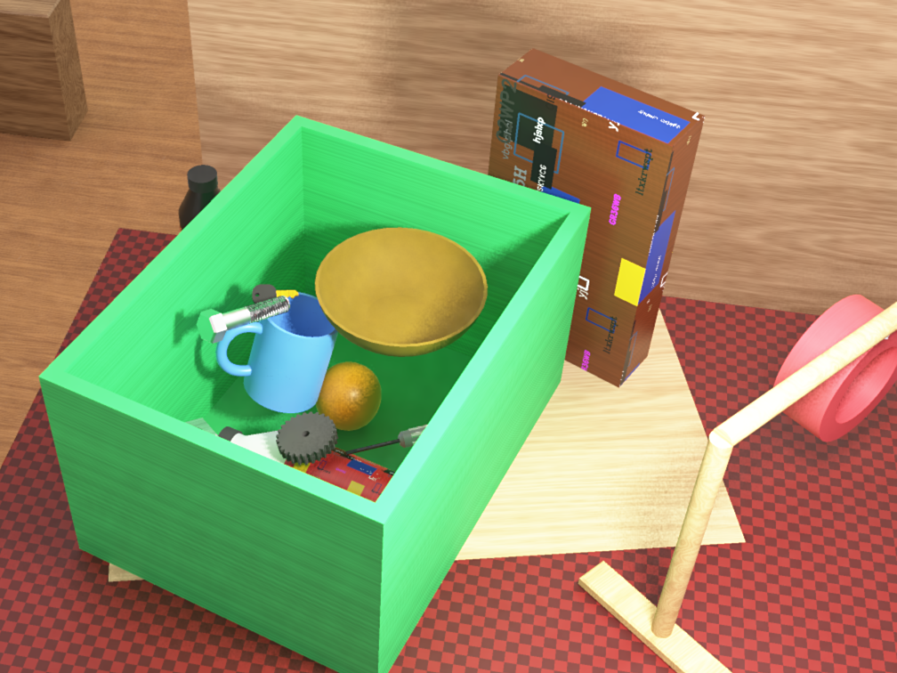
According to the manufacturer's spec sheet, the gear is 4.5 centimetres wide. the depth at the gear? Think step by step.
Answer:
True span ≈ 4.5 cm, as given
Edges: (279, 447), (335, 428)
Apparent span = √((335 − 279)² + (447 − 428)²) = 59 px
Focal length ≈ 1290 px
Distance from the camera = focal length × true span ÷ apparent span = 1290 × 4.5 ÷ 59 = 98.4 cm
